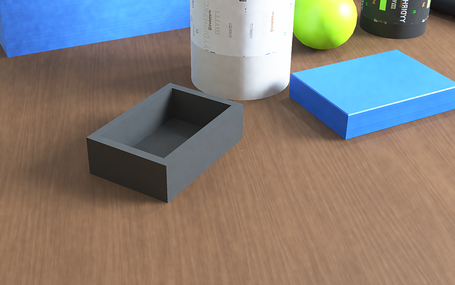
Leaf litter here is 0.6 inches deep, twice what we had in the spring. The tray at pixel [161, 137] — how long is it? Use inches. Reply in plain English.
4.3 inches end to end.

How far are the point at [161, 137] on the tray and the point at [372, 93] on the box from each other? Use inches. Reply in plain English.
About 6.7 inches apart.

